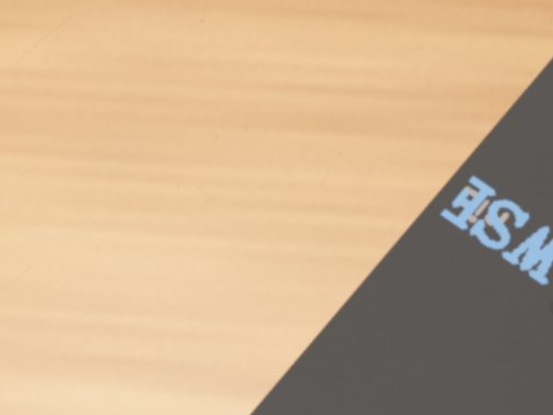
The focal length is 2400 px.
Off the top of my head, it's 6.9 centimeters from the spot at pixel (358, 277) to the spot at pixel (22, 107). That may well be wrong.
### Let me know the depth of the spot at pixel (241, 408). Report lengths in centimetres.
Approx. 24.7 centimeters

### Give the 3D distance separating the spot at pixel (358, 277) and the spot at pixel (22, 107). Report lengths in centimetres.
Approx. 4.3 centimeters

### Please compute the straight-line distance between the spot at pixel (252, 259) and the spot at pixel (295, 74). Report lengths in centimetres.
Approx. 2.2 centimeters

